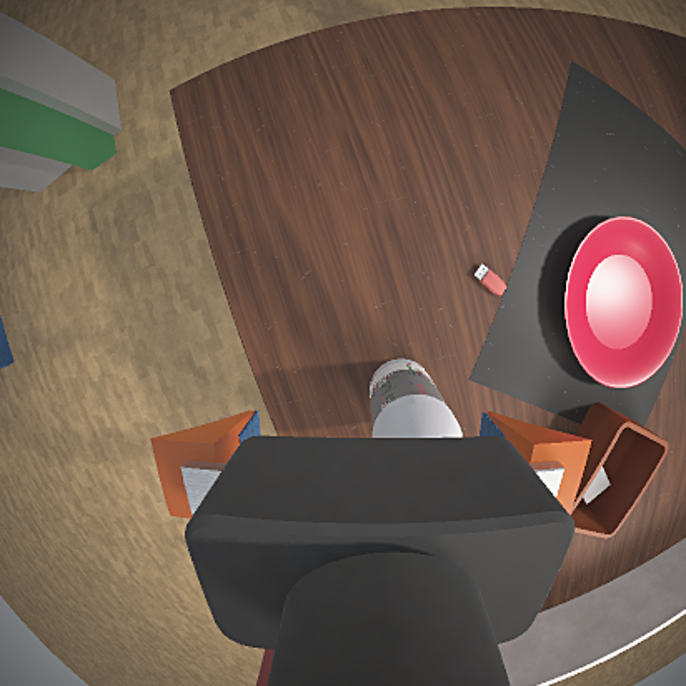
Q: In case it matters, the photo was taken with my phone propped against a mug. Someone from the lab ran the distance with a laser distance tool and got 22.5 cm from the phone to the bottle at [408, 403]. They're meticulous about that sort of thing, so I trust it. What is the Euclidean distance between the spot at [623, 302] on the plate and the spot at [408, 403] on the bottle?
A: 29.6 cm.
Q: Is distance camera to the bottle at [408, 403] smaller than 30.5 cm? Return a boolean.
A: True
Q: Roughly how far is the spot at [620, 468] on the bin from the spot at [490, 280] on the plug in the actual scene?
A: 31 cm.
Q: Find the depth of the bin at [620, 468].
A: 34.5 cm.
